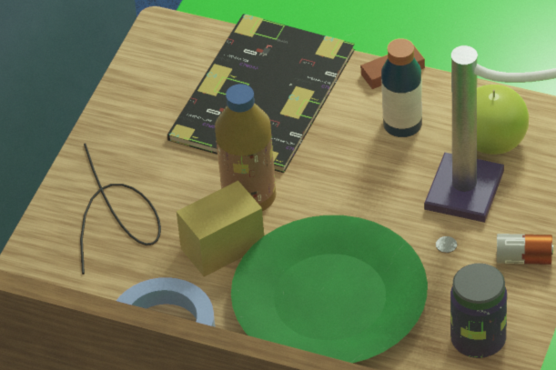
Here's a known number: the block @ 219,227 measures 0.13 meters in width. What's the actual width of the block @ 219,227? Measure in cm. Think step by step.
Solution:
Physical span ≈ 13.0 cm (from the question)
No estimate is needed, so the answer is 13.0 cm.
